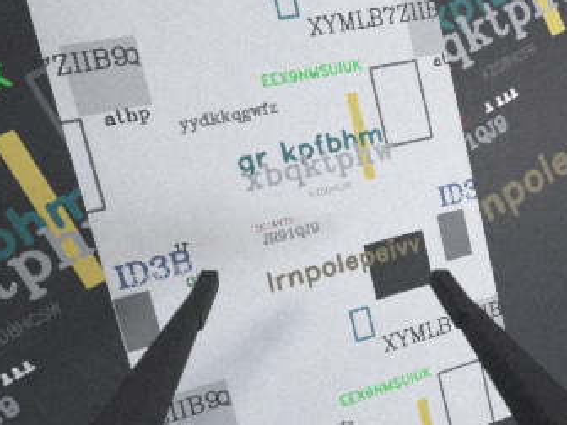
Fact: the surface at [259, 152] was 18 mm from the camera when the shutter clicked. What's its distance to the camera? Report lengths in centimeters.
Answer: It looks closer to 18 centimetres, so I'd double-check that 18 mm.
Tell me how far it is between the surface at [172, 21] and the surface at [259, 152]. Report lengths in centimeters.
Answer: 7.8 centimetres
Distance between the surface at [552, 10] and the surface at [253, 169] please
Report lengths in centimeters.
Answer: 21 centimetres
